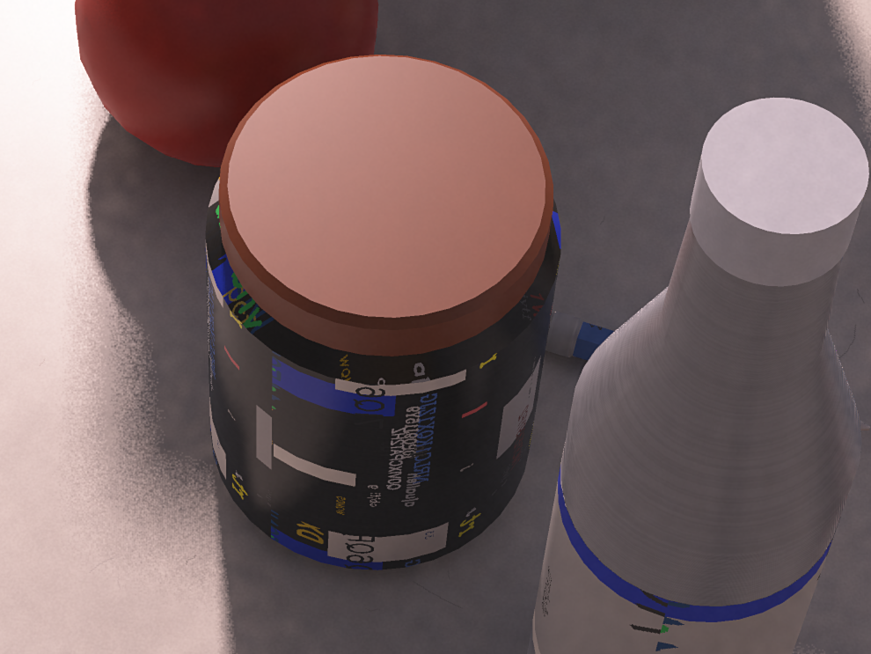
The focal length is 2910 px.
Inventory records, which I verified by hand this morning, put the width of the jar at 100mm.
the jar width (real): 100mm
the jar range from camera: 802mm
